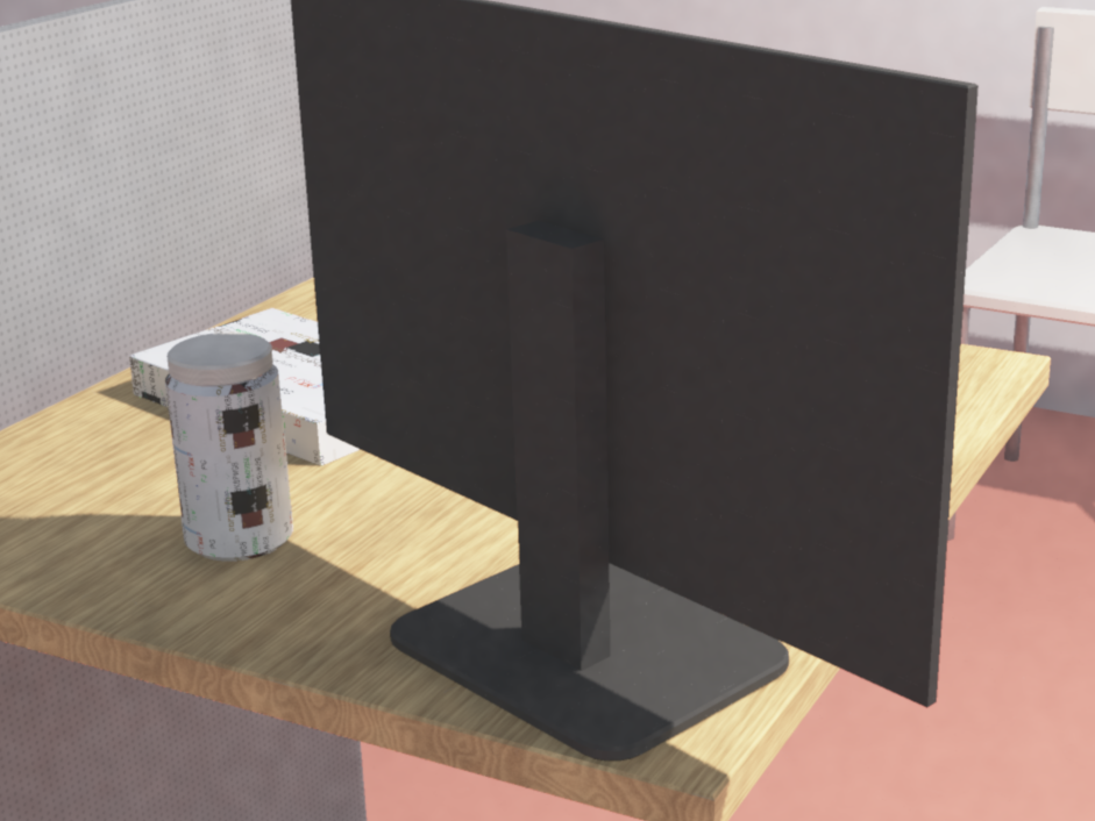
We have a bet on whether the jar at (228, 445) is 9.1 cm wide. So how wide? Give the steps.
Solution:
Depth ≈ 124.4 cm
Edges: (174, 451), (284, 441)
Apparent span = √((284 - 174)² + (451 - 441)²) = 110 px
Focal length ≈ 1800 px
Physical span = depth × apparent span / focal length = 124.4 × 110 / 1800 = 7.6 cm
